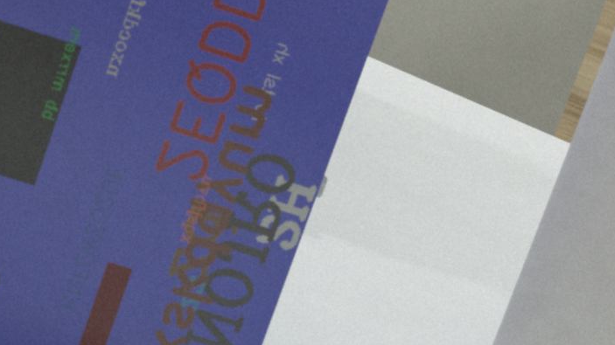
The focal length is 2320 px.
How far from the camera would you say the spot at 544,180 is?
56.4 cm.
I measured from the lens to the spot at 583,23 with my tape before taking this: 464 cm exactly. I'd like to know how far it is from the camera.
464 cm.
